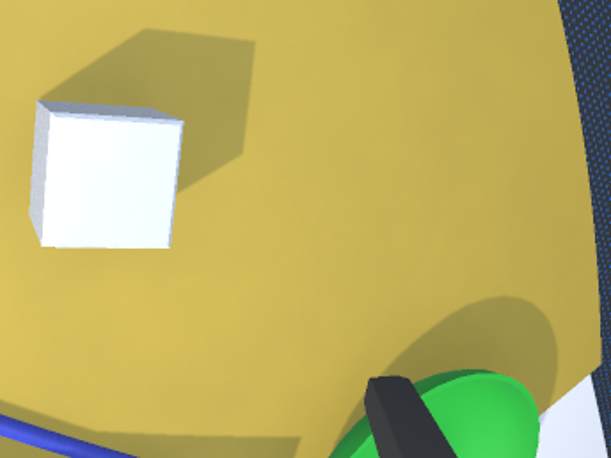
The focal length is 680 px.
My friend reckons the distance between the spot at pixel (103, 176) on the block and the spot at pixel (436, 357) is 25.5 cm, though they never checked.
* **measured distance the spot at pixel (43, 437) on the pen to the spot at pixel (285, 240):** 12.6 cm.
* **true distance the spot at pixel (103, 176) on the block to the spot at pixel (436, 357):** 21 cm.
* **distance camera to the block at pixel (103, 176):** 19.3 cm.
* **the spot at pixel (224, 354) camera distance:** 27.9 cm.
